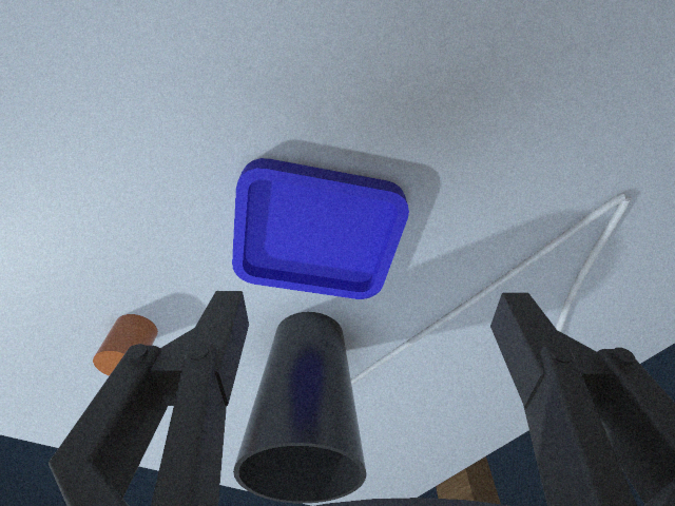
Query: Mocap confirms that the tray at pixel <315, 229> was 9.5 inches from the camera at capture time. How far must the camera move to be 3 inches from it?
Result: 6.5 inches
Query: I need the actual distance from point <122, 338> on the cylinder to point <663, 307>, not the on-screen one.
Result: about 15.6 inches
